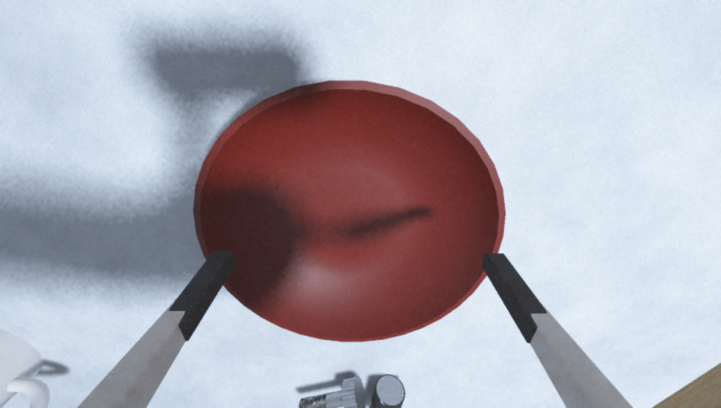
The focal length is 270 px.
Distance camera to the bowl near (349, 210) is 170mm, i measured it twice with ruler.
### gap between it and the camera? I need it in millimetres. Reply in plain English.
The depth is 170mm.

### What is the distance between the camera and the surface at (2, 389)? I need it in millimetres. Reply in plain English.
223mm.

